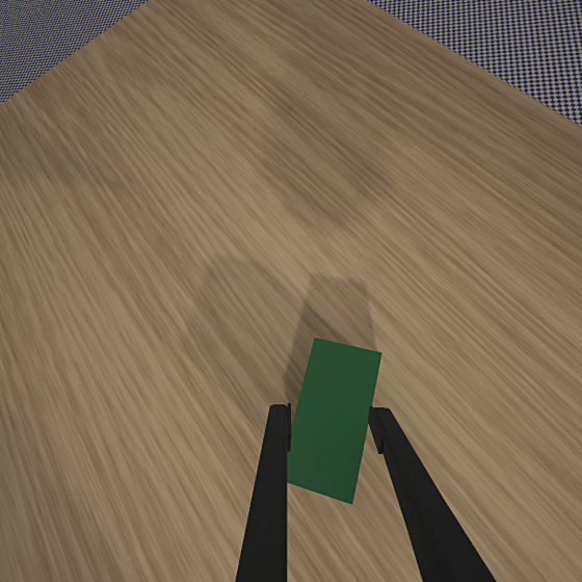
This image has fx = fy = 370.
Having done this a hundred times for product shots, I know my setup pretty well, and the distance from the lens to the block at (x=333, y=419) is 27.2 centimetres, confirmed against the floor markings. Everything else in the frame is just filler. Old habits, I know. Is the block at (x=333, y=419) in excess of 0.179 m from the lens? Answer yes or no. yes
